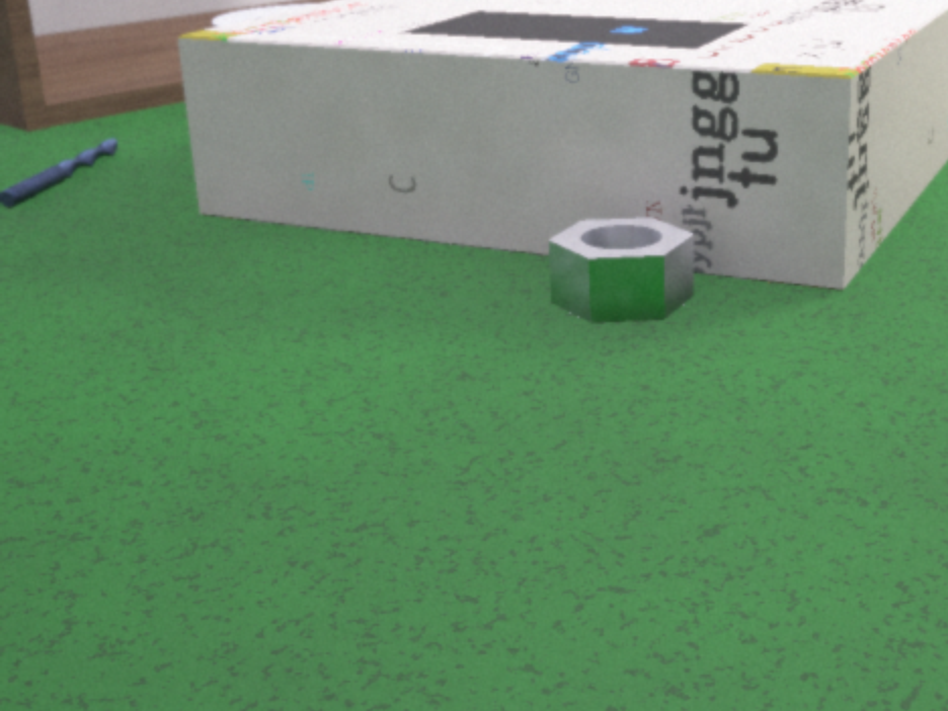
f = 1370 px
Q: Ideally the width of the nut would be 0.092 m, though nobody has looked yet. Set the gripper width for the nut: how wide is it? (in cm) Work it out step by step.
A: Distance: about 34.6 cm
Edges: (549, 269), (693, 269)
Apparent size = 693 - 549 = 144 px
True size = distance * apparent size / focal length = 34.6 * 144 / 1370 = 3.6 cm
